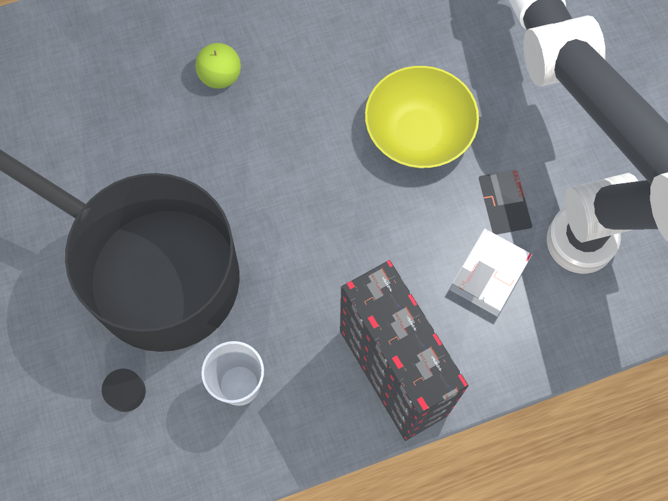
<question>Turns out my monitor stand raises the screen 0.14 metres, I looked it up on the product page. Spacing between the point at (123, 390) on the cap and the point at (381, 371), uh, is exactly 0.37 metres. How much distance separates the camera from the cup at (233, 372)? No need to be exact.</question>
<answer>That's 1.33 metres.</answer>
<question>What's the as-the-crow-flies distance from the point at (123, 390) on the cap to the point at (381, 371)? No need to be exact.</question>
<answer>No need to estimate: it's 0.37 metres.</answer>
